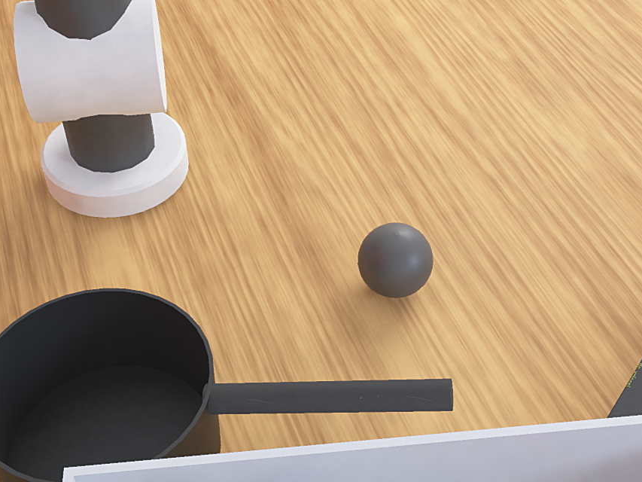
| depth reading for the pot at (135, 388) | 76 centimetres. |
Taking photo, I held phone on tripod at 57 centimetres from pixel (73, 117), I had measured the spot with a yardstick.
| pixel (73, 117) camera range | 57 centimetres. |
